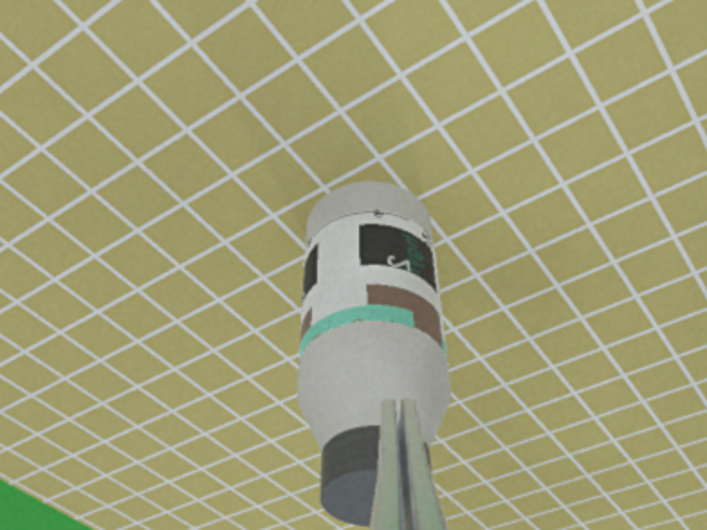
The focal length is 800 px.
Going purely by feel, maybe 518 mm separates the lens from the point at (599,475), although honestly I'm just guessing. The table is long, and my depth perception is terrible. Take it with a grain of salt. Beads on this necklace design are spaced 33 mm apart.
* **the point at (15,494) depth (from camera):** 1890 mm
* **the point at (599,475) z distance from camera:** 404 mm
